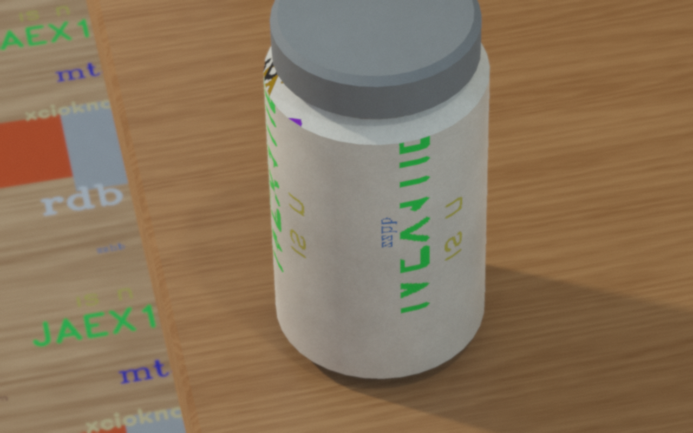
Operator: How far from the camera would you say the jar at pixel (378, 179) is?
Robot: 28 inches
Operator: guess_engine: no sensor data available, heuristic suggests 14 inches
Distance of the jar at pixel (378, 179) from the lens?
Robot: 28 inches
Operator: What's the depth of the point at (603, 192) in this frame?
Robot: 32.6 inches
